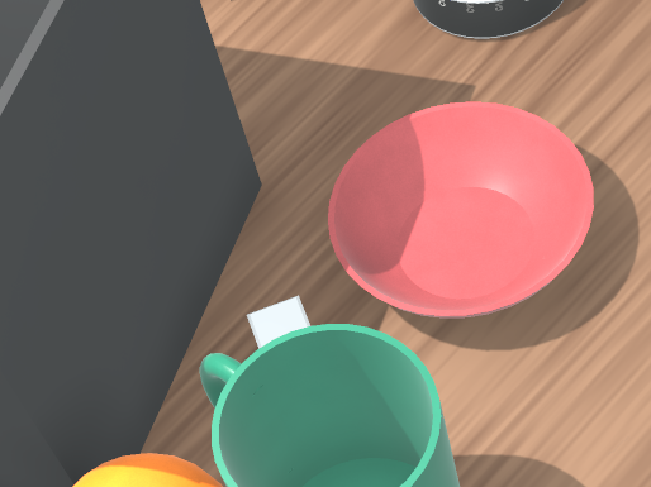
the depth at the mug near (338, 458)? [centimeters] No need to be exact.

74

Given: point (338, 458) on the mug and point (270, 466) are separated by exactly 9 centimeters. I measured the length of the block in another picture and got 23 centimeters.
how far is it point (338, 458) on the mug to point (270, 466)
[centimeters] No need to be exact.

9

